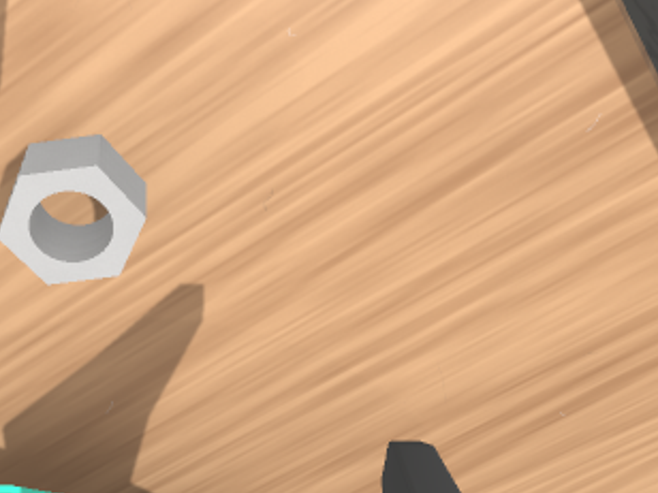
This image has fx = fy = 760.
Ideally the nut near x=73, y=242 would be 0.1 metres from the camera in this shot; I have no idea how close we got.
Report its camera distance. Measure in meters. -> Maybe 0.19 metres.
